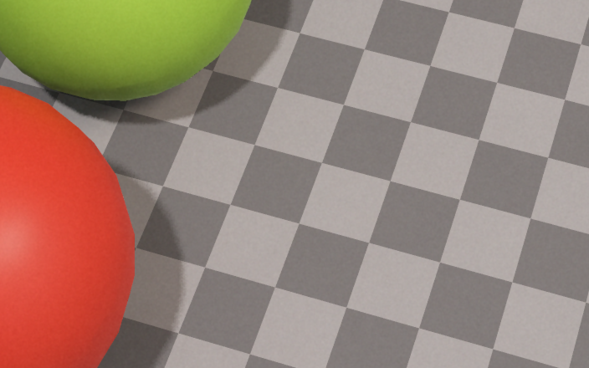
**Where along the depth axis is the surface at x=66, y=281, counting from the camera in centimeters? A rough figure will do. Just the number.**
25

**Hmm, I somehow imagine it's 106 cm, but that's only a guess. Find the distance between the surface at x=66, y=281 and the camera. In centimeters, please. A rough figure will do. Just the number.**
25

